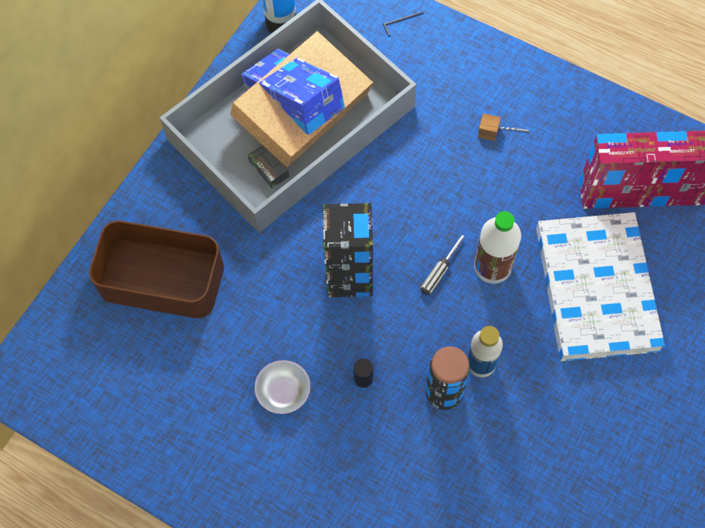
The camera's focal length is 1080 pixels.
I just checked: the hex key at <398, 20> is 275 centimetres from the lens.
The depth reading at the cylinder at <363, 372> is 230 centimetres.
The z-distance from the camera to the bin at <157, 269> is 248 centimetres.
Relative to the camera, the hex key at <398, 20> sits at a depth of 275 centimetres.
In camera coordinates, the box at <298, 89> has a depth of 249 centimetres.
